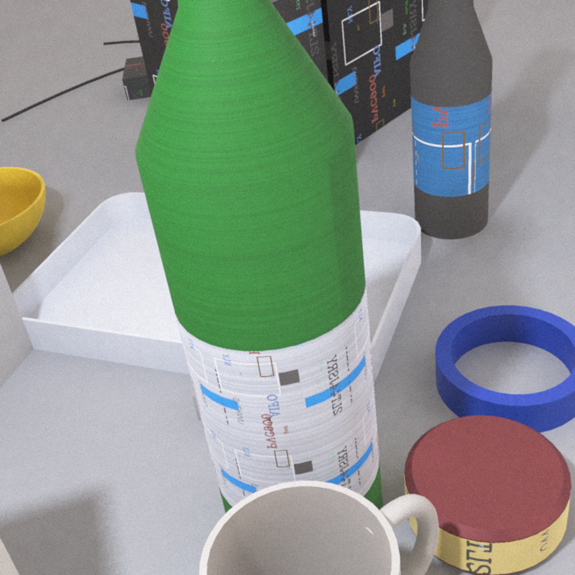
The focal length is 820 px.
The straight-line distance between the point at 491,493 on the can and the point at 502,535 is 2.4 cm.
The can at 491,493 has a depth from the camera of 41.5 cm.
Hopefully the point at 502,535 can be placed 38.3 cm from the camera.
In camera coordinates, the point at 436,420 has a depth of 50.7 cm.
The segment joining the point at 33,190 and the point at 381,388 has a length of 40.1 cm.
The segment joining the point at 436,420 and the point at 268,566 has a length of 16.8 cm.
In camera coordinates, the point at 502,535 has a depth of 39.7 cm.
